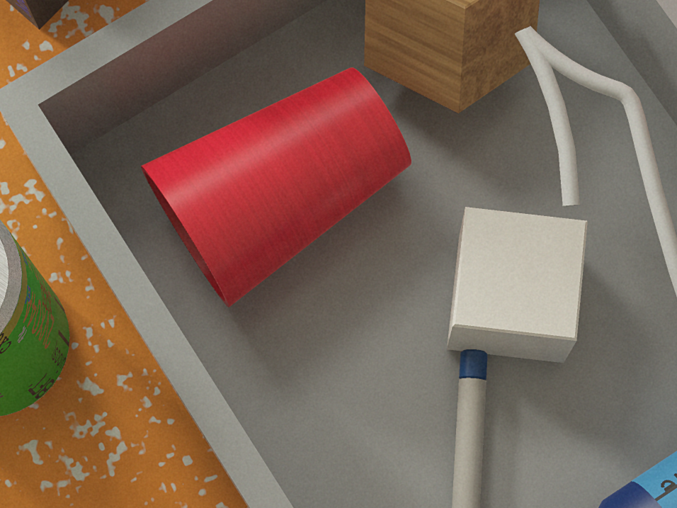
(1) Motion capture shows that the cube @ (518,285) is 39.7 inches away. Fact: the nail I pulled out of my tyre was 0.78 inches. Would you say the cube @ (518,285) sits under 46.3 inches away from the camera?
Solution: yes
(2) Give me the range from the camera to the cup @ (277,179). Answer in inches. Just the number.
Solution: 39.6
